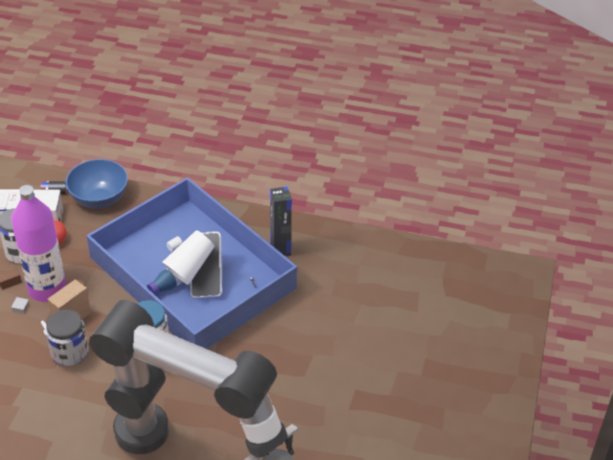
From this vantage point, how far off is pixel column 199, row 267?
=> 262 cm
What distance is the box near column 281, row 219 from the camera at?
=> 267 cm
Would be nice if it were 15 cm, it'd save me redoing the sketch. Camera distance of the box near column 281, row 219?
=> 267 cm
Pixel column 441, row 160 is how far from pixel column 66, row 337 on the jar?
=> 215 cm
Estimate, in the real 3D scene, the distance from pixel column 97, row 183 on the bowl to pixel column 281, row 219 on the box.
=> 54 cm
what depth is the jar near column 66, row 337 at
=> 245 cm
